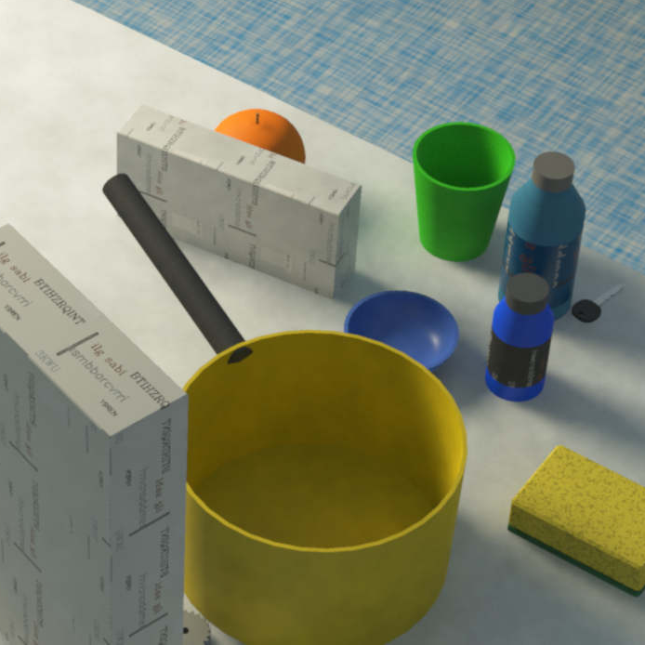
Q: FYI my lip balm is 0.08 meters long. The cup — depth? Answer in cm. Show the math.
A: True size ≈ 10.6 cm
Edge pixels: (464, 122), (464, 260)
Apparent size = 260 - 122 = 138 px
Focal length ≈ 2720 px
Depth = focal length · true size / apparent size = 2720 · 10.6 / 138 = 208.9 cm
